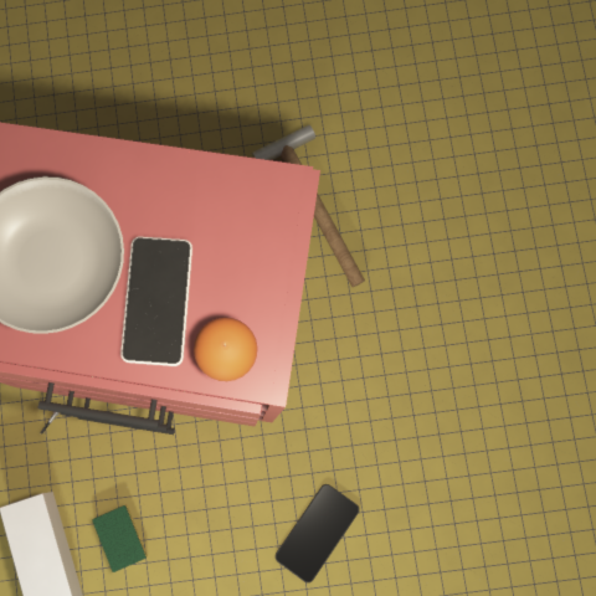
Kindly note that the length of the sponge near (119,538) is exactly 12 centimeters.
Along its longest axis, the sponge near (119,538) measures 12 centimeters.
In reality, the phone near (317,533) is 10 centimeters wide.
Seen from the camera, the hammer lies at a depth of 207 centimeters.
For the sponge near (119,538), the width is 8 centimeters.
